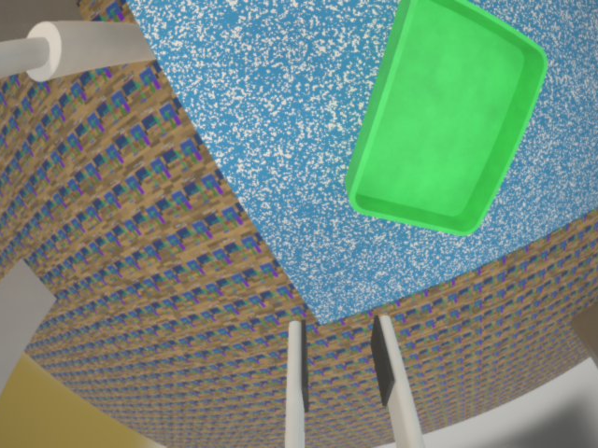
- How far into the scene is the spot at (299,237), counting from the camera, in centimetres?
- 45.1cm
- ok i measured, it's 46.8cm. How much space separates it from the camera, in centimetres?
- 46.8cm
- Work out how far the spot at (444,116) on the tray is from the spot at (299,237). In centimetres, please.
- 28cm
